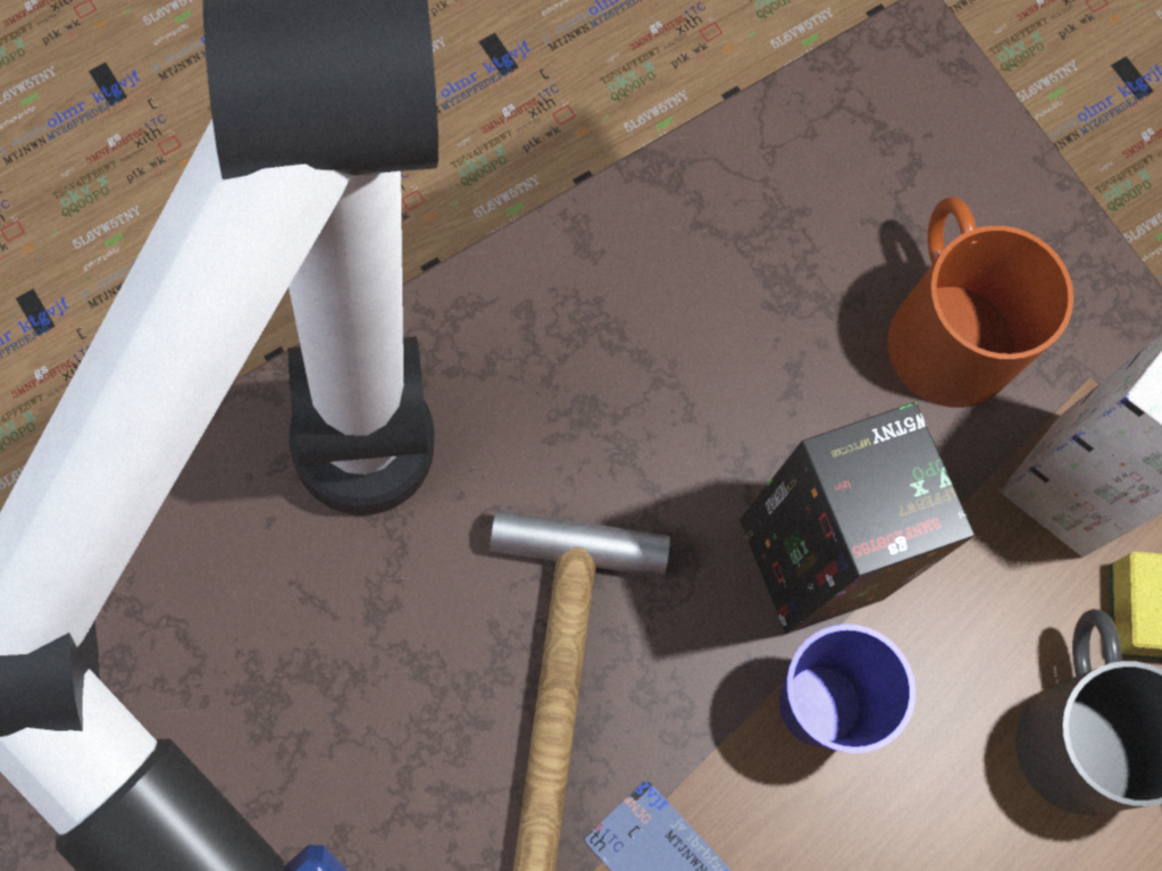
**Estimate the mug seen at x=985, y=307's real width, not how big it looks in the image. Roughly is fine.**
9 centimetres

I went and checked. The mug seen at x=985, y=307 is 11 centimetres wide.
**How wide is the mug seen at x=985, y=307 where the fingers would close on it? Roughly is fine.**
11 centimetres

